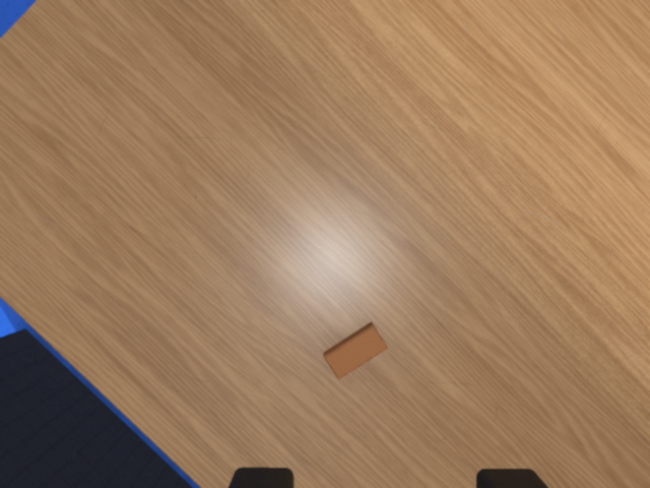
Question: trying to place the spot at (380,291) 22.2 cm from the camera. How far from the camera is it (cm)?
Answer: Around 38.4 cm

